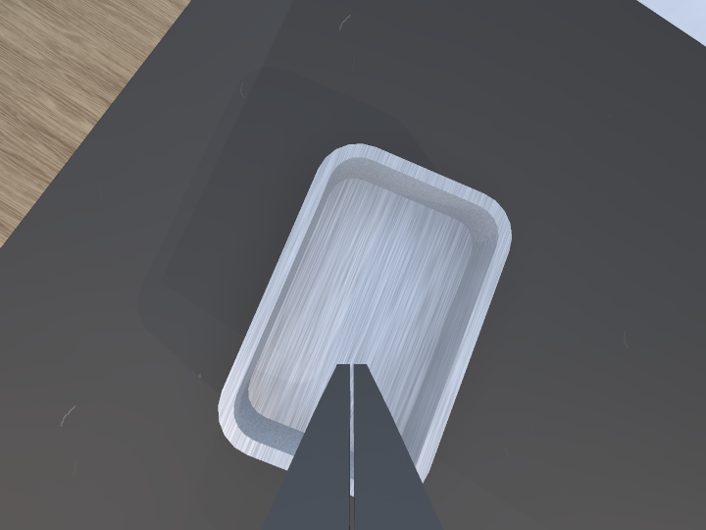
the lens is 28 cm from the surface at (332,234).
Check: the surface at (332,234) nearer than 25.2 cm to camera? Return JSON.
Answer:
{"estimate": false}
